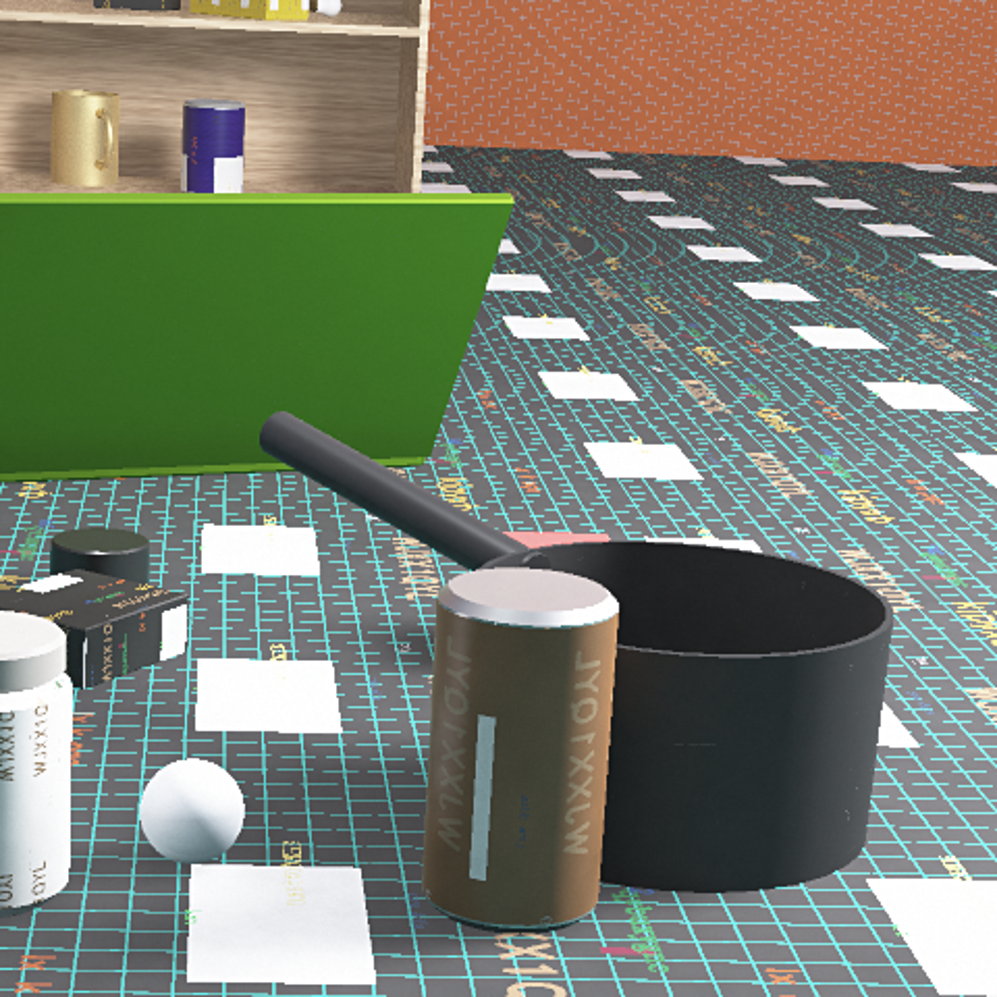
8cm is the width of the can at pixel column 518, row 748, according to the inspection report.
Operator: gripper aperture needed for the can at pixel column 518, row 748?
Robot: 8cm
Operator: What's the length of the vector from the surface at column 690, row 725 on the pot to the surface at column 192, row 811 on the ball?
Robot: approximately 23.8cm
